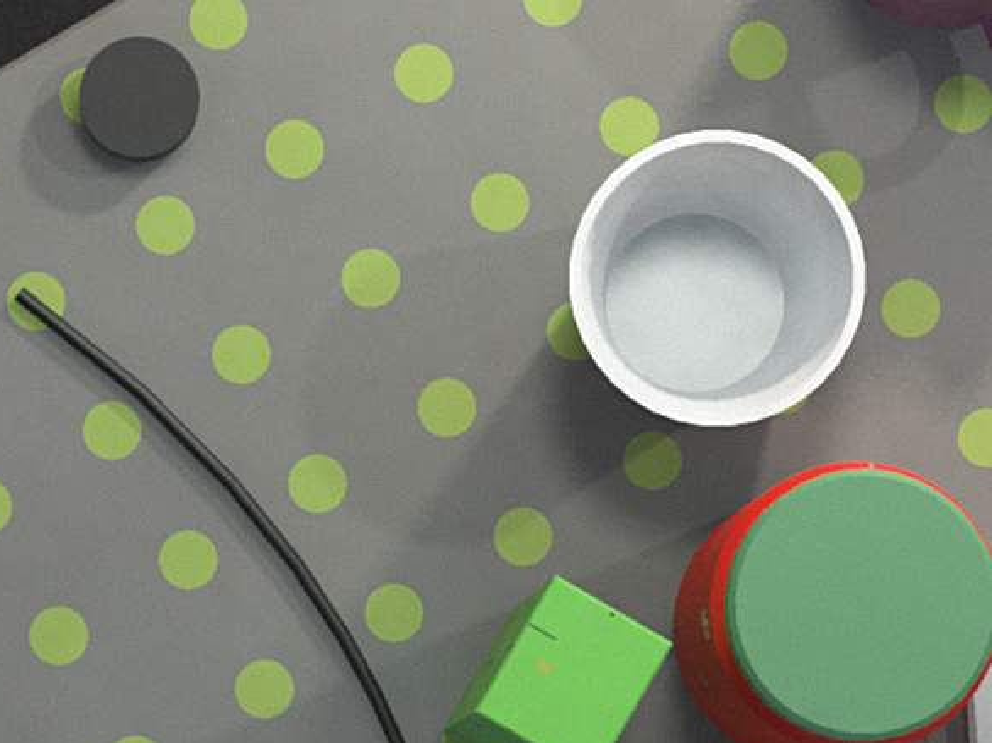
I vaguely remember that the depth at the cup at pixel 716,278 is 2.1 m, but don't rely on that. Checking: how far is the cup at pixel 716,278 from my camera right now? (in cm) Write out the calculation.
Real size ~ 8.5 cm
Opposite edges: (571, 277), (864, 277)
Size in pixels = 864 - 571 = 293 px
Focal length ~ 6070 px
Distance from the camera = focal length * real size / size in pixels = 6070 * 8.5 / 293 = 176.1 cm
